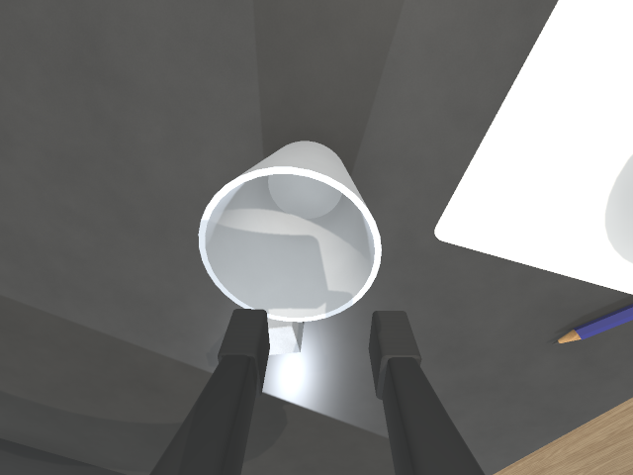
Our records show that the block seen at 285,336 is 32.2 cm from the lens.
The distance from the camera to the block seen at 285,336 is 32.2 cm.
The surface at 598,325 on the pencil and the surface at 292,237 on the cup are 32.6 cm apart.
